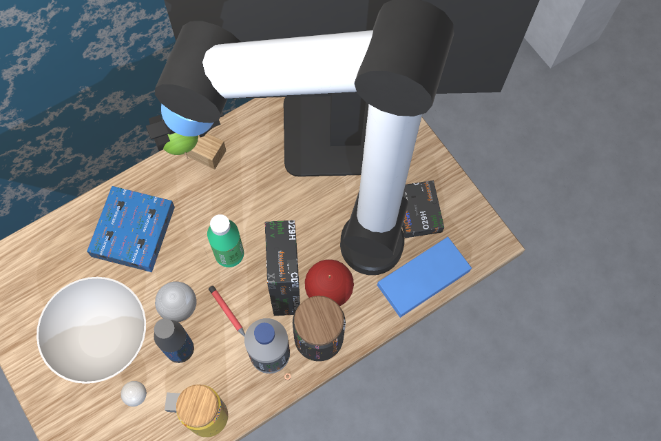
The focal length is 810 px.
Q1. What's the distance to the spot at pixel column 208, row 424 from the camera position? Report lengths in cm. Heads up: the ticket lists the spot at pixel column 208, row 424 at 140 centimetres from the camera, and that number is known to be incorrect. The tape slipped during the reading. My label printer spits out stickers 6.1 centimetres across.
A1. 117.6cm

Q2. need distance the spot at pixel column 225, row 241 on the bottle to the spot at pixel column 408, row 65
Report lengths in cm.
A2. 57.1cm

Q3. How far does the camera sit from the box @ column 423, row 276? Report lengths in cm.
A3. 135.3cm

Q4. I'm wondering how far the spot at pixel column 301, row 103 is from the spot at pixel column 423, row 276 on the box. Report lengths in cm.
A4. 39.4cm

